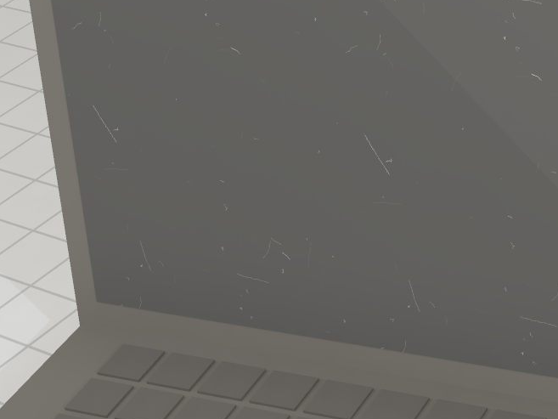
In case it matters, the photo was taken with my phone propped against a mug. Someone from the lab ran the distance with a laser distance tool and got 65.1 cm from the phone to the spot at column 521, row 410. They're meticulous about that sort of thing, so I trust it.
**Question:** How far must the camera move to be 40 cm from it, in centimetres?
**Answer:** That comes to 25.1 cm.

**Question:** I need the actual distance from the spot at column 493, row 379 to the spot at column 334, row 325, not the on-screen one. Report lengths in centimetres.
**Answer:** I get 6.1 cm.

